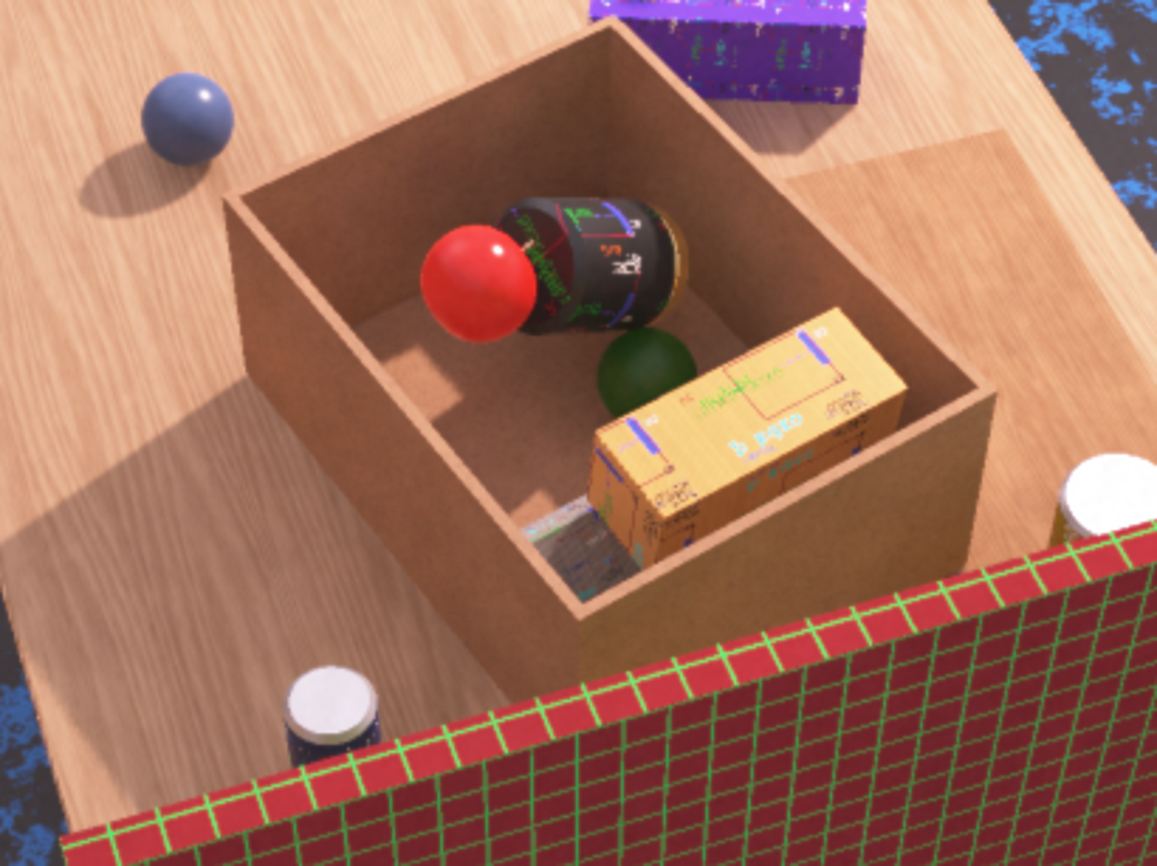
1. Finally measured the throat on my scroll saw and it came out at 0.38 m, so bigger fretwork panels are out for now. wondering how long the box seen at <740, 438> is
~0.19 m
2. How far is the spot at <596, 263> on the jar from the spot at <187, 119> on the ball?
~0.37 m
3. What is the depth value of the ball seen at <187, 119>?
~1.98 m
